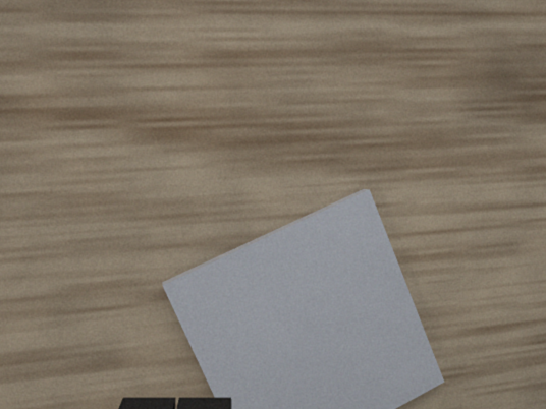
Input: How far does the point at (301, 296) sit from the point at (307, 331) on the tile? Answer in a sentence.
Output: Between the point at (307, 331) on the tile and the point at (301, 296), the distance is 1.6 centimetres.
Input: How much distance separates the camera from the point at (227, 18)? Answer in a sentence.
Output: The point at (227, 18) has a depth from the camera of 20.4 centimetres.
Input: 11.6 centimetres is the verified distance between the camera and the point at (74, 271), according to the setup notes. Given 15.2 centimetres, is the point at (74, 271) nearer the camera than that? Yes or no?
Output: Yes
